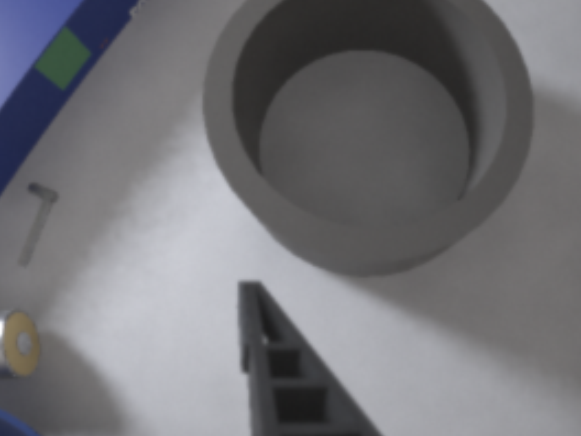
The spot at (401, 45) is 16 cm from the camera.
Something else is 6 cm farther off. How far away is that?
22 cm.

